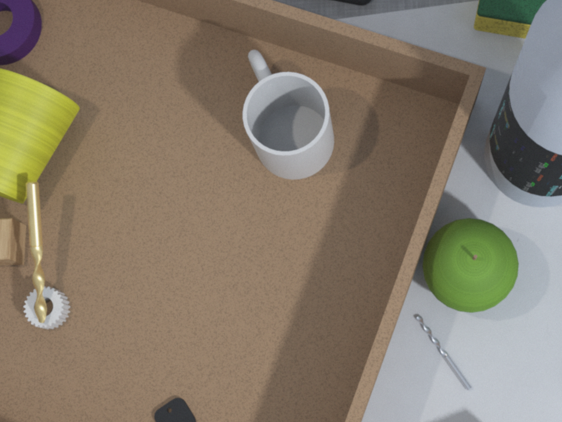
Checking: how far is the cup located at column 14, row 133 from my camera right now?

Around 74 cm.

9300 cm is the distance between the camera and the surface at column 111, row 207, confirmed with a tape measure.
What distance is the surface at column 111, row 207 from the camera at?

About 79.2 cm, going by the photo. Is 9300 cm a typo?

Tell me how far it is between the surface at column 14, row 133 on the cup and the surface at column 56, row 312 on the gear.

Around 14.6 cm.

